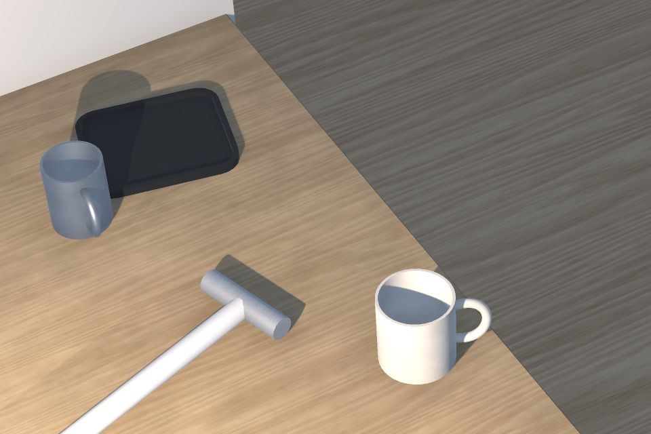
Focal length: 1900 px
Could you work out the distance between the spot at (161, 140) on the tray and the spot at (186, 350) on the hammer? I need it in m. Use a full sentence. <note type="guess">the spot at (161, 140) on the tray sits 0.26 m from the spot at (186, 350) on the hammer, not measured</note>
As the crow flies, the spot at (161, 140) on the tray to the spot at (186, 350) on the hammer is 0.36 m.
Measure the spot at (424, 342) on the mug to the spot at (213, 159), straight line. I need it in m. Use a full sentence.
Measured point to point, the spot at (424, 342) on the mug and the spot at (213, 159) are 0.43 m apart.
